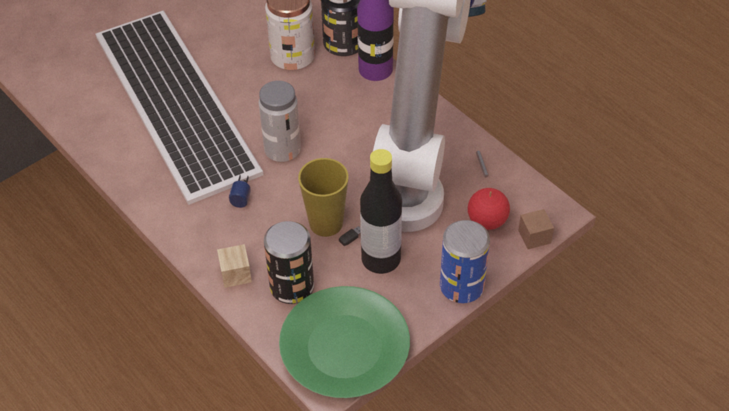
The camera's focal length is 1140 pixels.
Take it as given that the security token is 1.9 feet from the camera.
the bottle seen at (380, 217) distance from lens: 5.3 feet
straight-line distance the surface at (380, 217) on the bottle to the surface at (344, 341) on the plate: 0.6 feet
